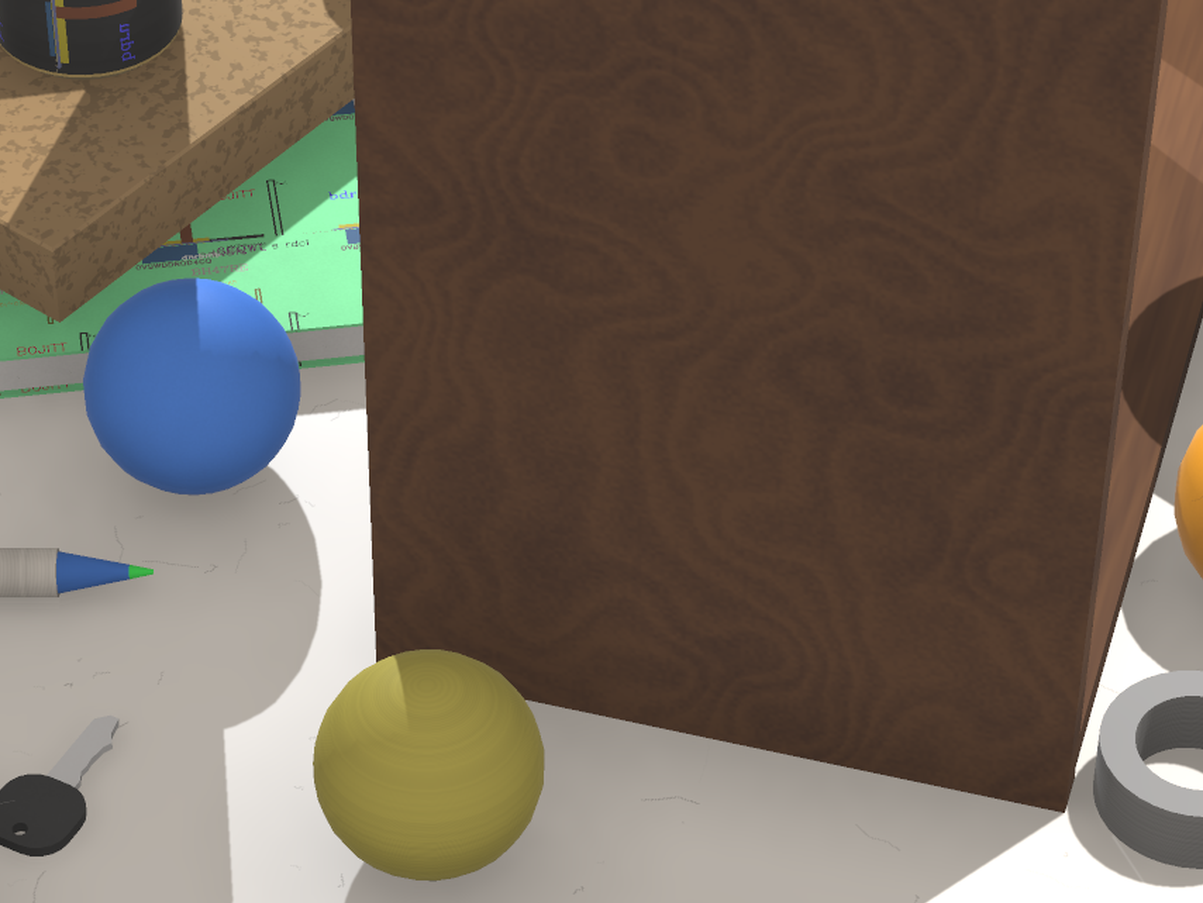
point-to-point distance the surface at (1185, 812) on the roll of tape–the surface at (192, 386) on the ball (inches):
10.9
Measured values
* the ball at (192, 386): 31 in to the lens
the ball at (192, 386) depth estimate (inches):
31
